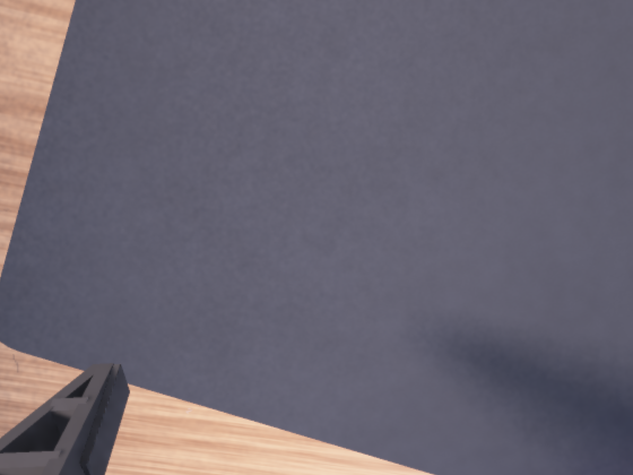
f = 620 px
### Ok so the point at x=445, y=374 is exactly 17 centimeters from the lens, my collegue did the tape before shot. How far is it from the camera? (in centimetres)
17 centimeters.

